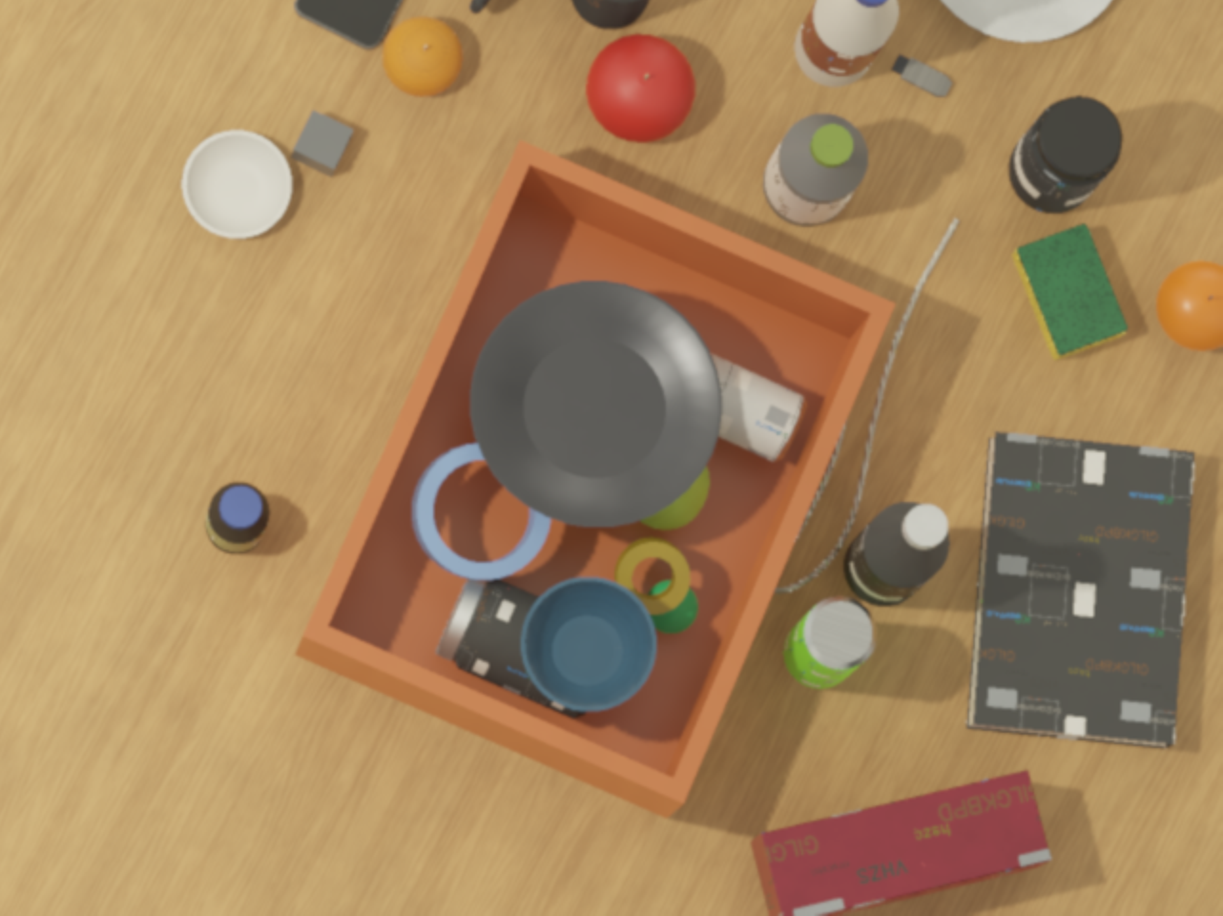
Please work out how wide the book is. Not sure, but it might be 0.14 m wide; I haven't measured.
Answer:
0.15 m
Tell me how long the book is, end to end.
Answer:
0.22 m
